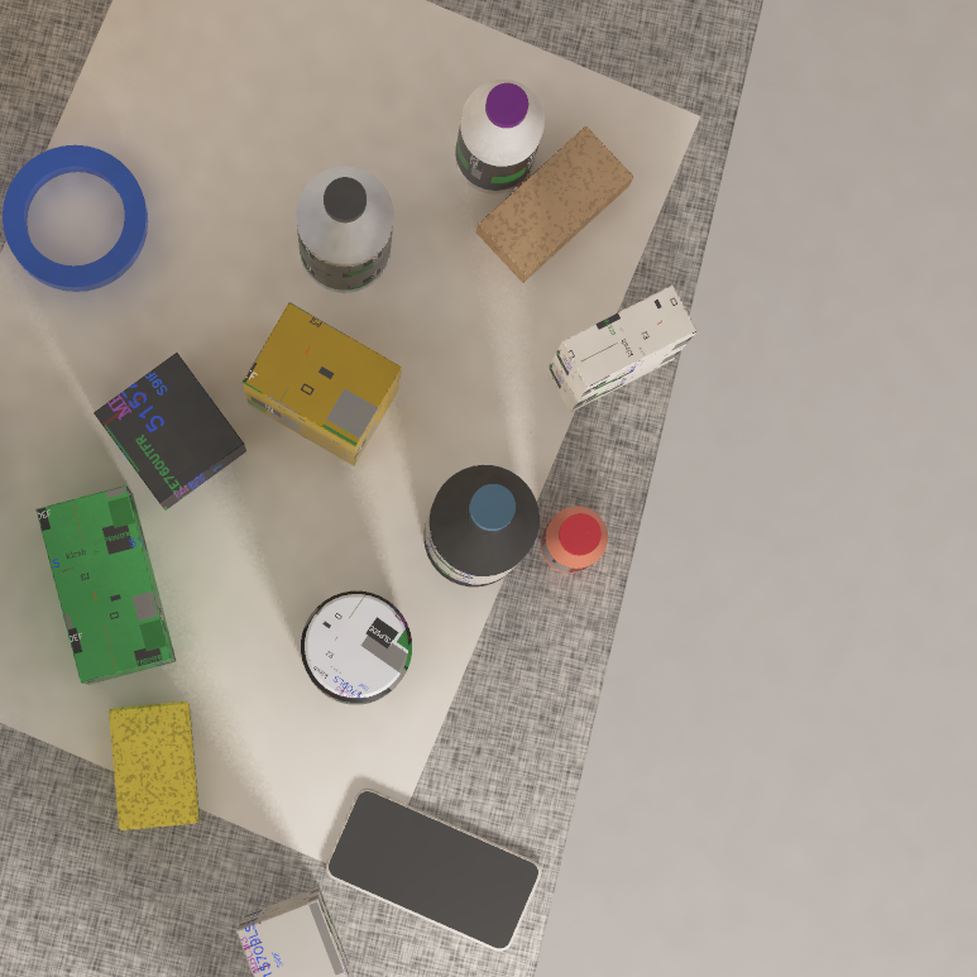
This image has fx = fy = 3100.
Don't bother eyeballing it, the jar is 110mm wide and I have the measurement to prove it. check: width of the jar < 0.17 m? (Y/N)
Y.
